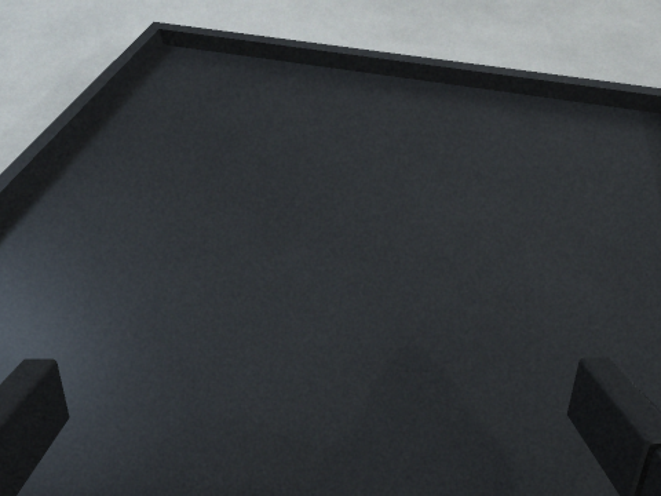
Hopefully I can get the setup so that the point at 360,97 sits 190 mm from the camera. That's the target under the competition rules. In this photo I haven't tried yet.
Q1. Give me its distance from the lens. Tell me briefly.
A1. It's roughly 238 mm from the lens.

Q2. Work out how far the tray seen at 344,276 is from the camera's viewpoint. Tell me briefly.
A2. About 171 mm.

